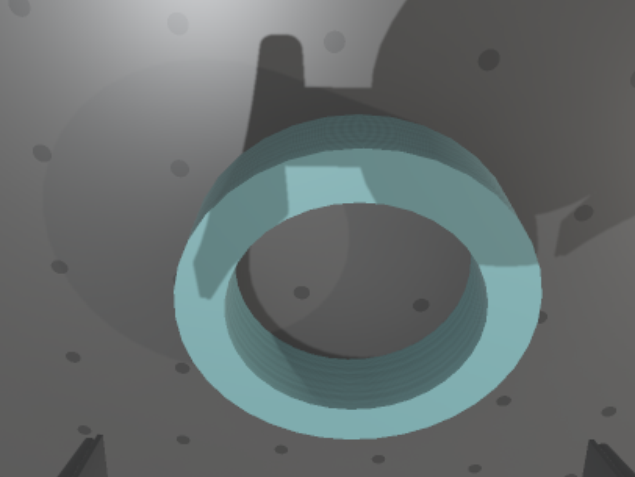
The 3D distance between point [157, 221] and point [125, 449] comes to 4.5 in.
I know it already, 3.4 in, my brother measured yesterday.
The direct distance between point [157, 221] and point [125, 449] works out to 3.4 in.
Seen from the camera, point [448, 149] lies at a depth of 4.7 in.
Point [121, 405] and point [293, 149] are 4.1 in apart.
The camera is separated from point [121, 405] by 6.8 in.
